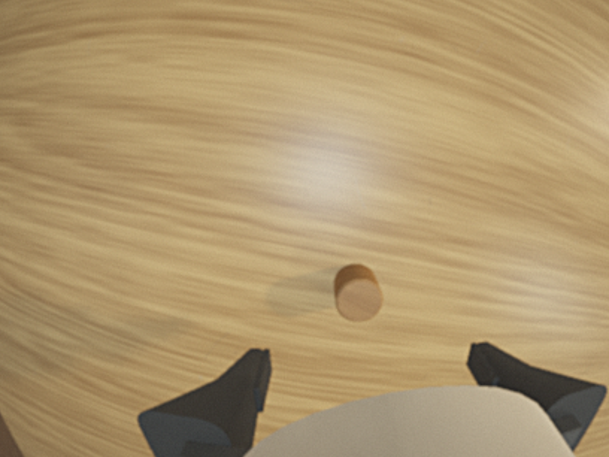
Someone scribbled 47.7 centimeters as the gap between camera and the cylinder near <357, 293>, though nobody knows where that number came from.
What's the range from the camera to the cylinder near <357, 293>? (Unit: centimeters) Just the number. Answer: 15.8
